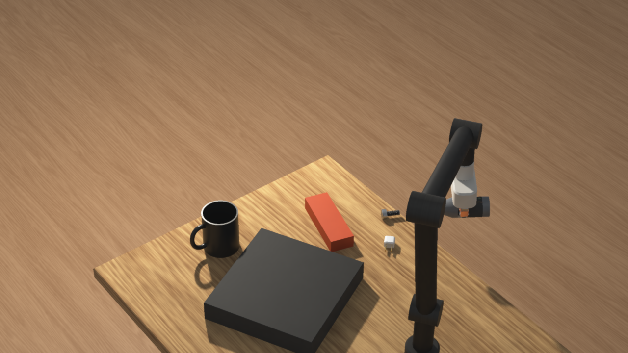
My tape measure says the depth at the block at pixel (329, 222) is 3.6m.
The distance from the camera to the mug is 3.5m.
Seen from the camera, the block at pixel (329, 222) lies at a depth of 3.6m.
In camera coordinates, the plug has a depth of 3.6m.
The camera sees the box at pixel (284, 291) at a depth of 3.3m.
